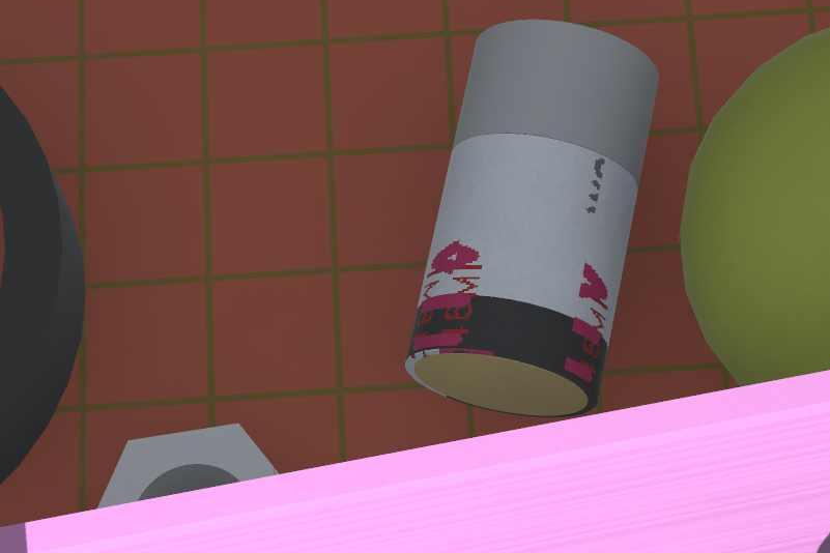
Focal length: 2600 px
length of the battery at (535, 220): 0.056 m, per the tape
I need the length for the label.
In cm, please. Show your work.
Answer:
Physical span = 5.6 cm (as stated)
Answer: 5.6 cm
